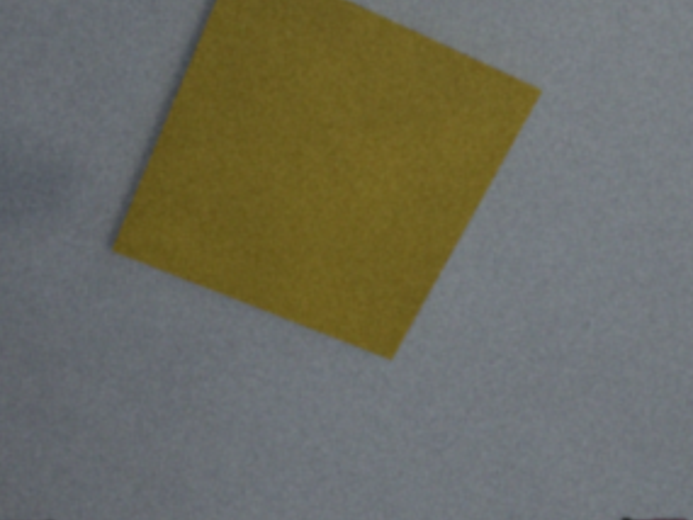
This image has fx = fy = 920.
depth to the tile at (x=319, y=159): 0.248 meters
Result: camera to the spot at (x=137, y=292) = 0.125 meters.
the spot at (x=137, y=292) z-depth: 0.125 meters
